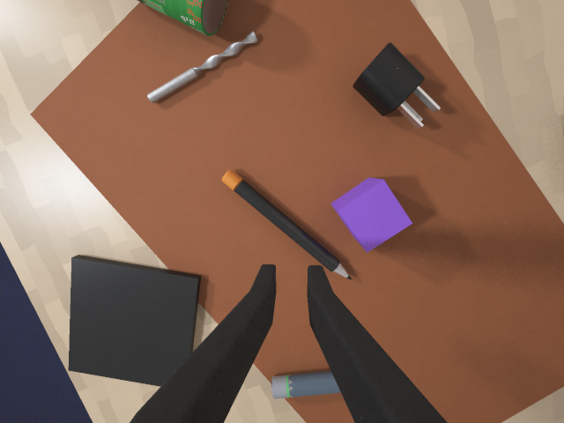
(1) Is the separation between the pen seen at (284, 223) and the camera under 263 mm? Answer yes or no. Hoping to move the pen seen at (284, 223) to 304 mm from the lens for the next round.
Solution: Yes
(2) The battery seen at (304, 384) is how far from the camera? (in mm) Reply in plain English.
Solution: The distance between the lens and the battery seen at (304, 384) is 197 mm.
